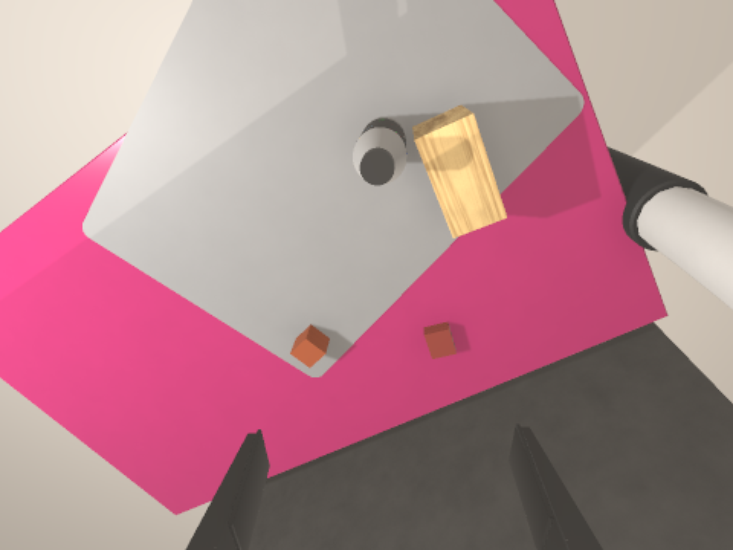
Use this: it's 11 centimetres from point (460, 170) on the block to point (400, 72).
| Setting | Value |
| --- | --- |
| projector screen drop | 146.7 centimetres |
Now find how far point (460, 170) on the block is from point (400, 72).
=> 11 centimetres.
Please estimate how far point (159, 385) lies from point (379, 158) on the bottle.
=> Approx. 44.7 centimetres.
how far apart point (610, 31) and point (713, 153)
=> Approx. 34.4 centimetres.
